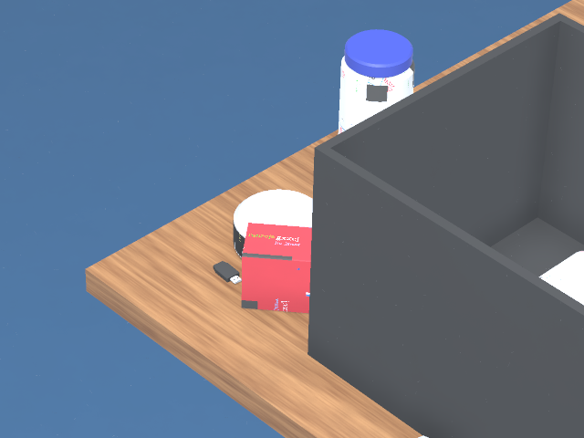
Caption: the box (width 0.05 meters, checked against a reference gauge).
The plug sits 1.56 meters from the camera.
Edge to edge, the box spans 0.05 meters.
